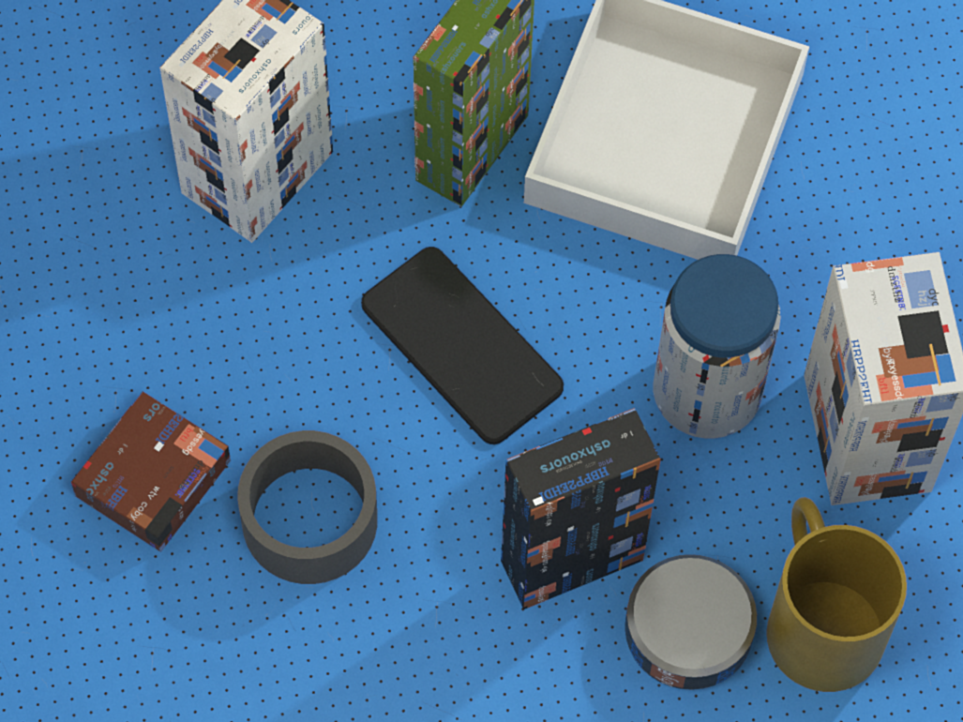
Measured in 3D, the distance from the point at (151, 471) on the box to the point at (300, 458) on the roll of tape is 0.1 m.
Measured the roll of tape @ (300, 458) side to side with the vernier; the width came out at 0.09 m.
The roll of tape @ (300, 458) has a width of 0.09 m.
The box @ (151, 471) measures 0.08 m across.
